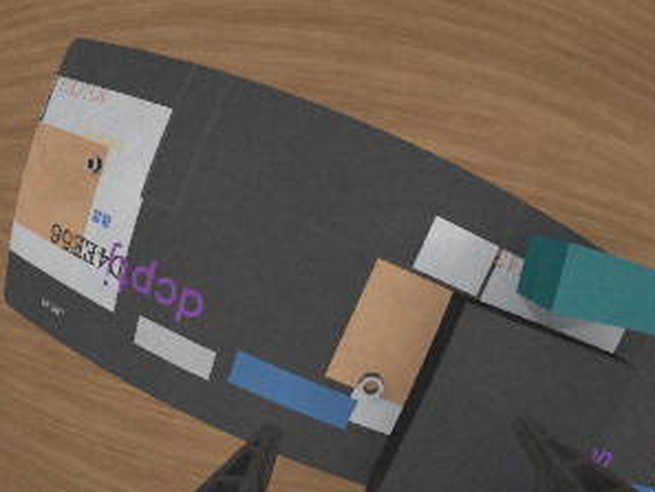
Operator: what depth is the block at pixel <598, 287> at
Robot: Roughly 147 mm
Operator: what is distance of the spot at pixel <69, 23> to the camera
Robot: Roughly 202 mm
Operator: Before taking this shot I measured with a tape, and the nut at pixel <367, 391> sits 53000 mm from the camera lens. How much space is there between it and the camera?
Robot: It looks closer to 202 mm, so I'd double-check that 53000 mm.
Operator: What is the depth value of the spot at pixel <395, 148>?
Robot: Roughly 192 mm
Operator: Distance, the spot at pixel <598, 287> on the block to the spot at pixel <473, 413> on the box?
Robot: Roughly 91 mm
